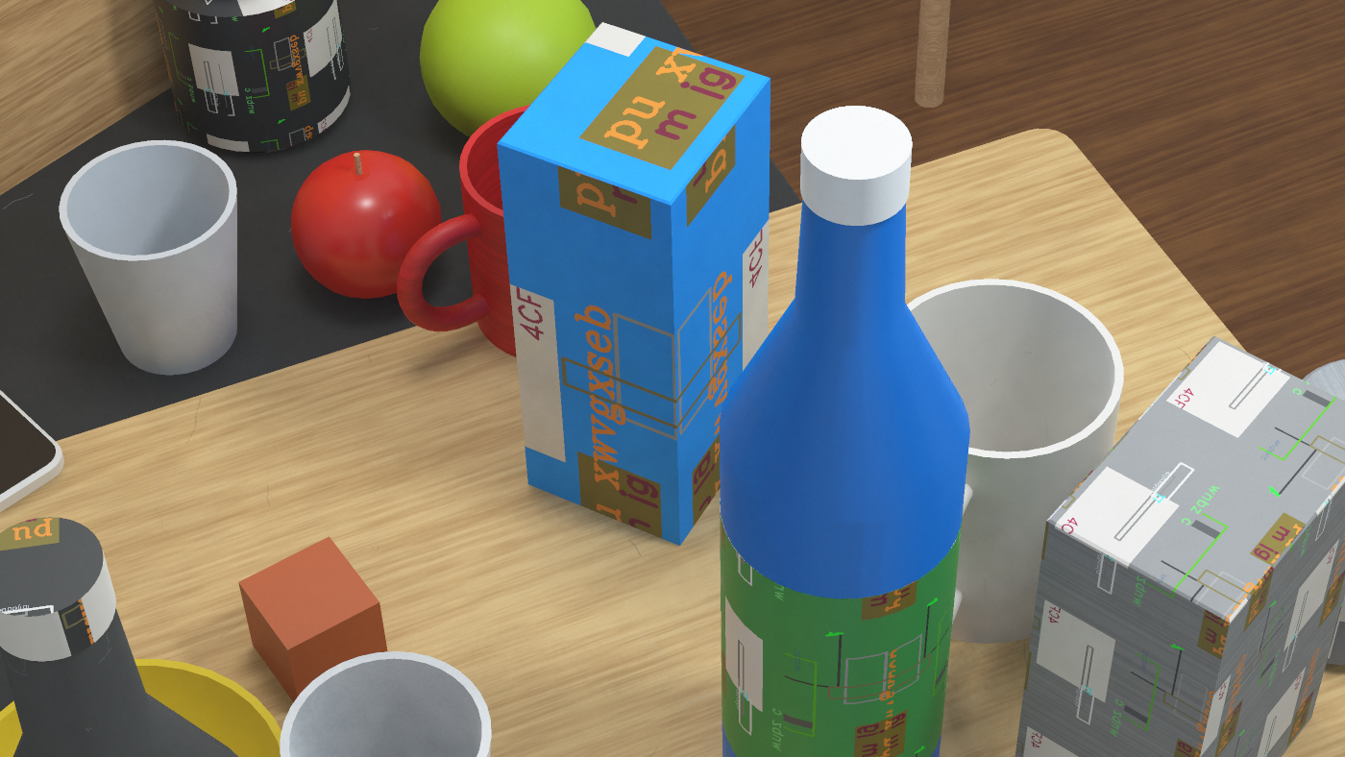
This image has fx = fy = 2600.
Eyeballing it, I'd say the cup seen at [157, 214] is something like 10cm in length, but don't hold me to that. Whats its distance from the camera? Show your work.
Actual size ≈ 9.3 cm
Endpoints: (147, 141), (147, 371)
Size in pixels = 371 - 141 = 230 px
Depth = focal length × actual size / size in pixels = 2600 × 9.3 / 230 = 105.1 cm
